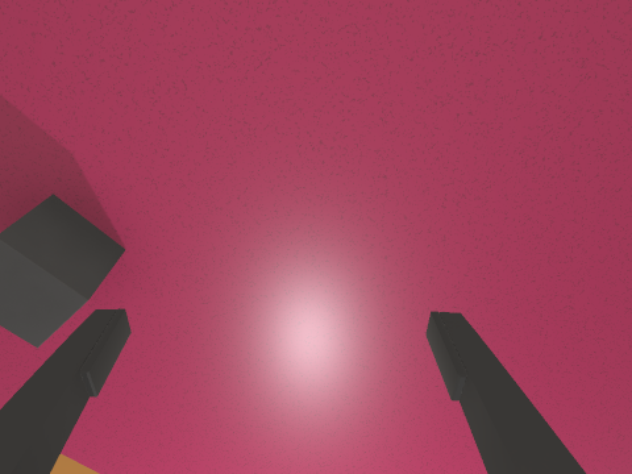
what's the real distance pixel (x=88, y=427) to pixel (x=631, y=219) 43.2 centimetres
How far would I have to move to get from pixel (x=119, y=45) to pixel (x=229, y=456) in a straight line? 33.9 centimetres
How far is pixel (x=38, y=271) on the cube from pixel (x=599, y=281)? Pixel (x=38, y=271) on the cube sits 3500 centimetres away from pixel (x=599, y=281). It looks closer to 33.4 centimetres, so I'd double-check that 3500 centimetres.
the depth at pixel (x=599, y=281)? 27.1 centimetres
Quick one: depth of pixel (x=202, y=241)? 24.8 centimetres
